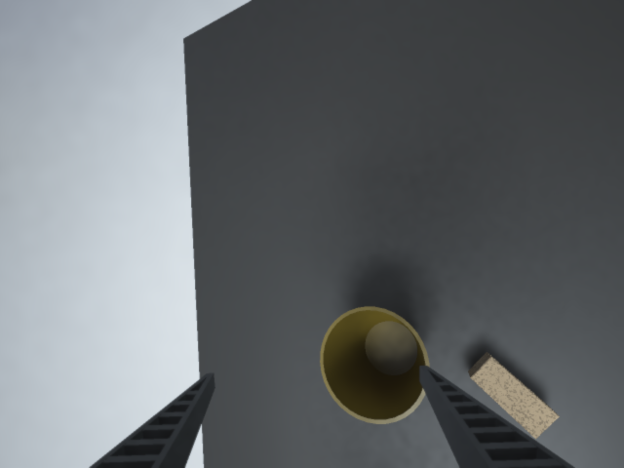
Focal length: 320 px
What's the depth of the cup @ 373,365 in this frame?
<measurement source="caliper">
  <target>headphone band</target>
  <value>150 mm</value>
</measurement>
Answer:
approximately 360 mm
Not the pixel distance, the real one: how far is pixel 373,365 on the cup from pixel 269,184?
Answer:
approximately 280 mm
